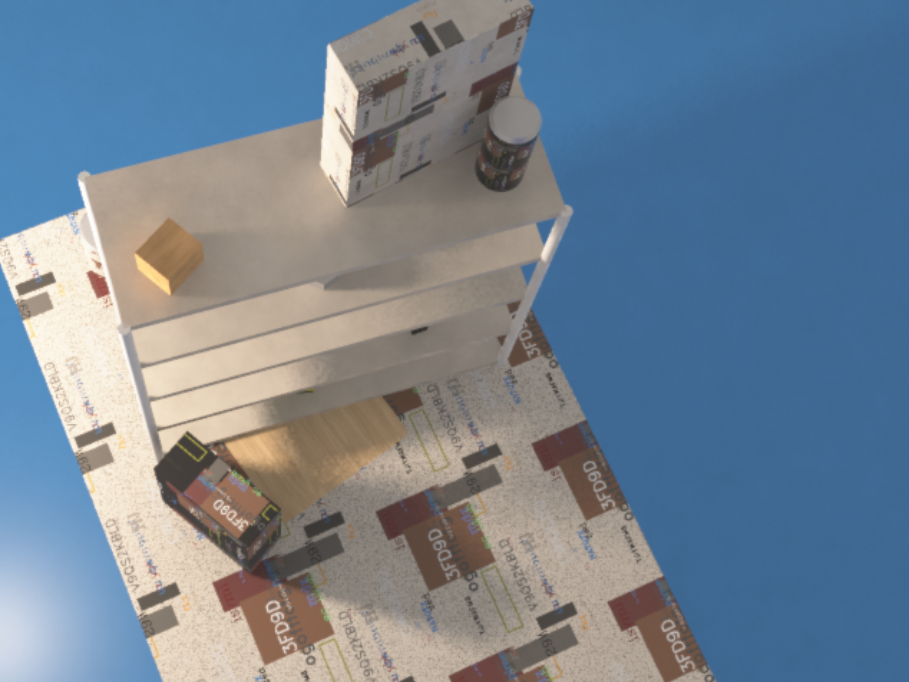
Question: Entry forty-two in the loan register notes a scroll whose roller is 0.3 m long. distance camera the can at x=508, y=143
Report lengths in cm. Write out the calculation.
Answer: Physical size ≈ 4.9 cm
Edges: (484, 137), (530, 150)
Size in the image = √((530 − 484)² + (150 − 137)²) = 48 px
Focal length ≈ 1670 px
Depth = focal length × physical size ÷ size in the image = 1670 × 4.9 ÷ 48 = 170.5 cm
